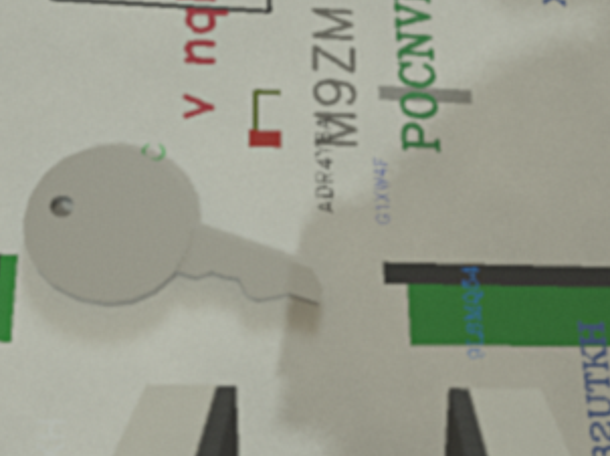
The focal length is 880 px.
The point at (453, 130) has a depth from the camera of 168 millimetres.
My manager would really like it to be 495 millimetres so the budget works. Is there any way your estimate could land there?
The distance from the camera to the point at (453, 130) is 168 millimetres.
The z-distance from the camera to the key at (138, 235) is 150 millimetres.
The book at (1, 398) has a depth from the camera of 141 millimetres.
